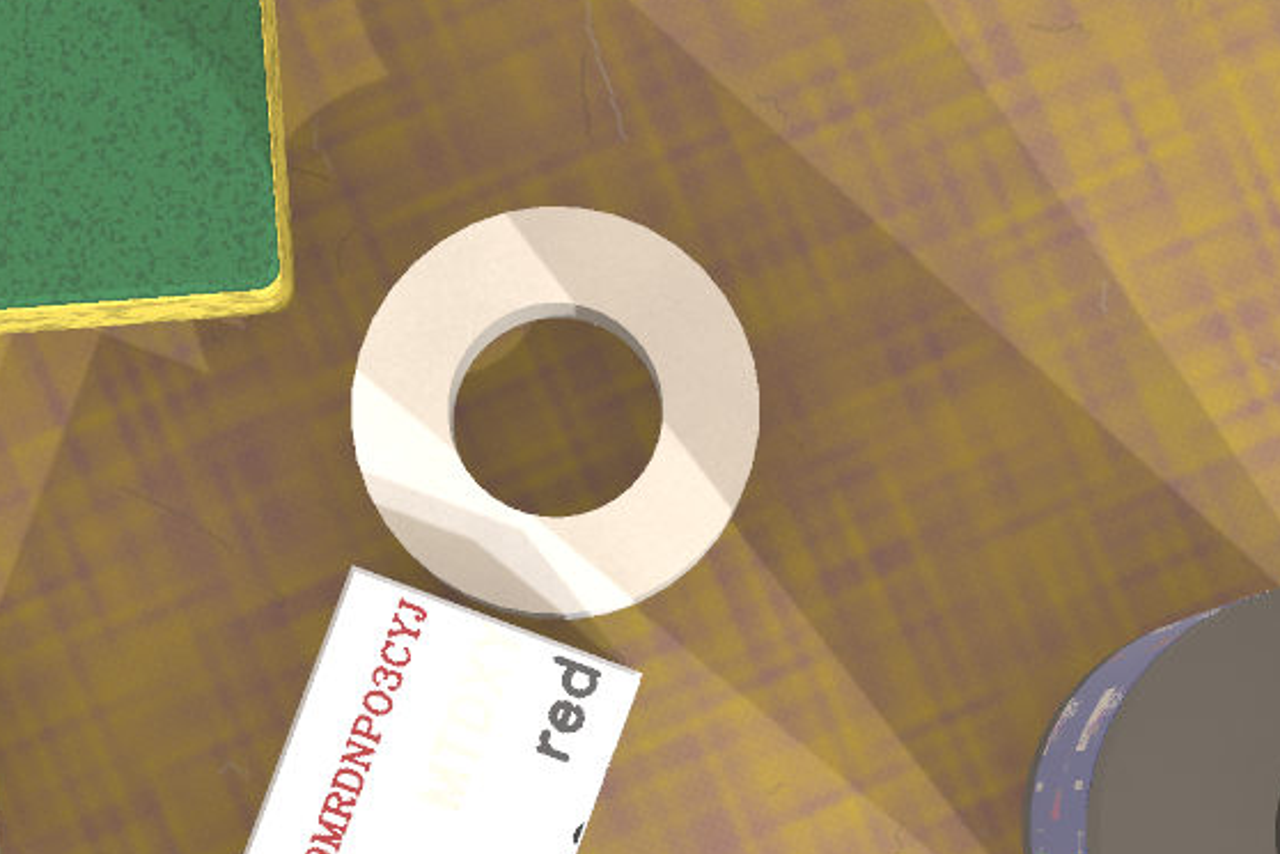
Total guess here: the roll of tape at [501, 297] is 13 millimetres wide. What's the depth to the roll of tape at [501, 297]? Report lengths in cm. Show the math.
True size ≈ 6.0 cm
Edge pixels: (352, 413), (758, 413)
Size in the image = 758 − 352 = 406 px
Focal length ≈ 4170 px
Distance from the camera = focal length × true size ÷ size in the image = 4170 × 6.0 ÷ 406 = 61.6 cm
